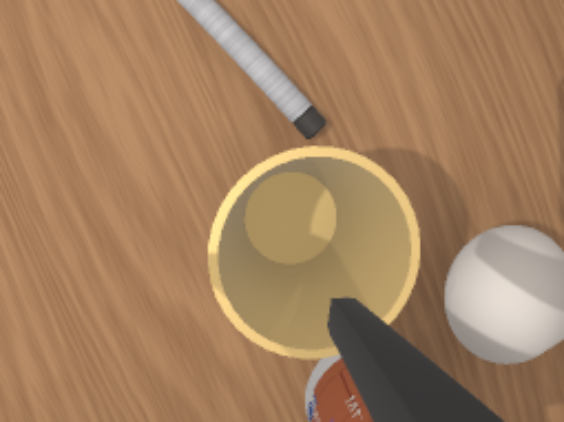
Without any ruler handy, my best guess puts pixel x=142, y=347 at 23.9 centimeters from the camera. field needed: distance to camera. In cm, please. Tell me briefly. In camera coordinates, pixel x=142, y=347 has a depth of 27.2 centimeters.
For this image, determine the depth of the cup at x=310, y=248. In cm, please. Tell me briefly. The distance from the camera to the cup at x=310, y=248 is 26.8 centimeters.
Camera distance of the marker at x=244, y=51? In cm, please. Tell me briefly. The camera is separated from the marker at x=244, y=51 by 24.7 centimeters.
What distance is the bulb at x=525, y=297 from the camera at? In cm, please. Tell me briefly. The camera is separated from the bulb at x=525, y=297 by 22.4 centimeters.
